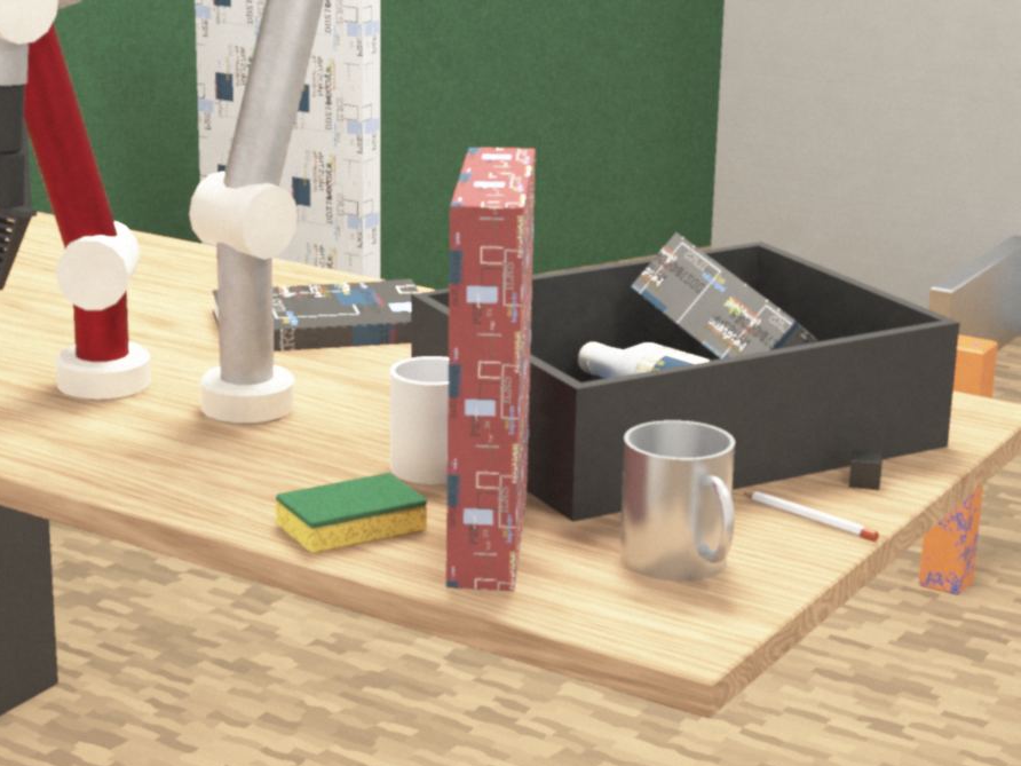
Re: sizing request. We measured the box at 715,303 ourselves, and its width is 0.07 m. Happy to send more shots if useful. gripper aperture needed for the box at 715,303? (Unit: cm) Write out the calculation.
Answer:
Real size: about 7.0 cm (as stated)
There's nothing to calculate: the width is 7.0 cm.
